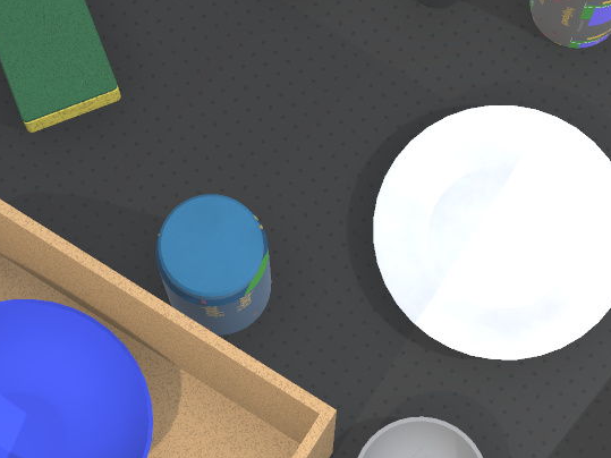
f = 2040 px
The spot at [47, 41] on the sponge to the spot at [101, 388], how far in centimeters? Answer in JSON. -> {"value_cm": 25}
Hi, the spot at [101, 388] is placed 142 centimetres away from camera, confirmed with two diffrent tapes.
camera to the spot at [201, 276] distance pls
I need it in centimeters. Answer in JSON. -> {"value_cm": 132}
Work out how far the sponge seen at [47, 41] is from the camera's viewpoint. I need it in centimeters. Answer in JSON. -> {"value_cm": 146}
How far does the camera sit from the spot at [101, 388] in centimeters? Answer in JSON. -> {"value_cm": 142}
